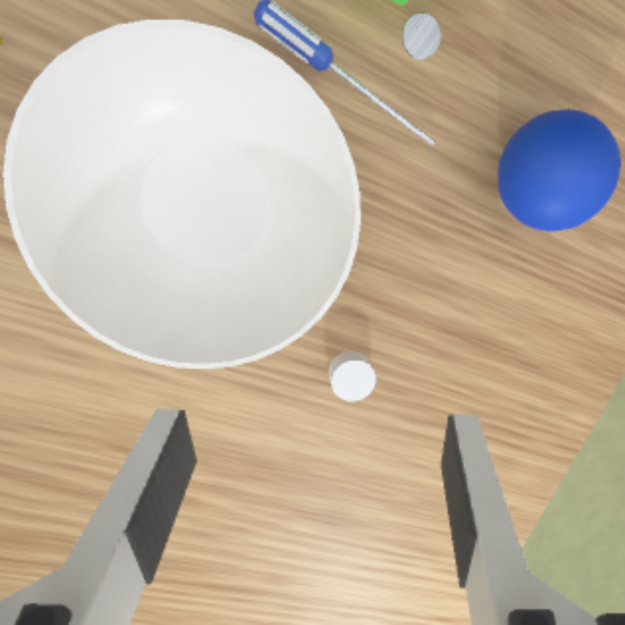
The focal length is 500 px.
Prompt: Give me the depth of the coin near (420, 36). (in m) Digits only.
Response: 0.284

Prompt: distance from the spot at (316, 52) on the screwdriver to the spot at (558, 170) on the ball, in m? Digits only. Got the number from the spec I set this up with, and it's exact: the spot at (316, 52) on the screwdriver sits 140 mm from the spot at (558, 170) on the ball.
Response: 0.14

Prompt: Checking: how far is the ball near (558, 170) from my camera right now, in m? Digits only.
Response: 0.249

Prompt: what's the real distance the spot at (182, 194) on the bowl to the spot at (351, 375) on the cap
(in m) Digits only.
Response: 0.147

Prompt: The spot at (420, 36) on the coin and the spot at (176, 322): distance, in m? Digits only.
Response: 0.21

